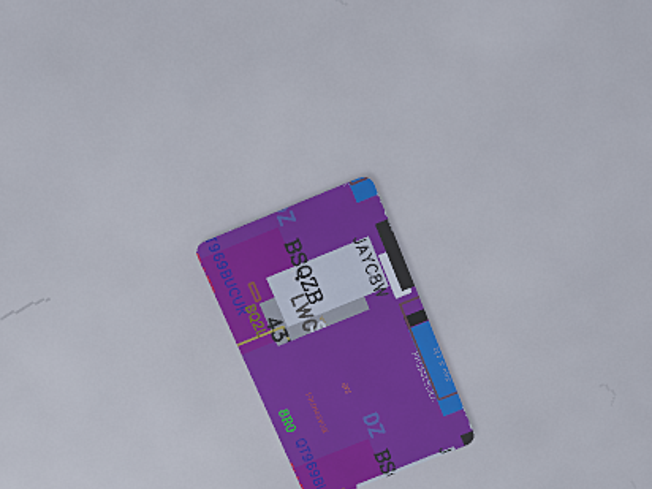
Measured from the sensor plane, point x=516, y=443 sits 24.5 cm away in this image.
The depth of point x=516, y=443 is 24.5 cm.
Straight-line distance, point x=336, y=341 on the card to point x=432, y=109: 8.8 cm.
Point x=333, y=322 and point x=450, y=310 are 4.2 cm apart.
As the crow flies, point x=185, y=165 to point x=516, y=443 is 15.7 cm.
